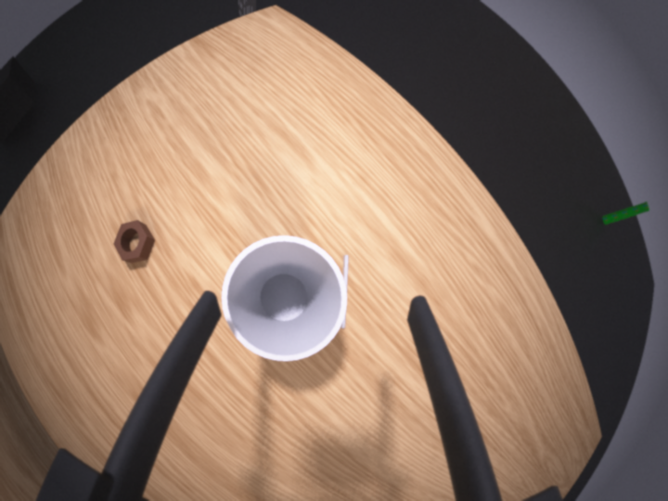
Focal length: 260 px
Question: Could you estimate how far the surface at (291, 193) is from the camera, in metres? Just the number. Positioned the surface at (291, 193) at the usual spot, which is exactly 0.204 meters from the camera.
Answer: 0.204

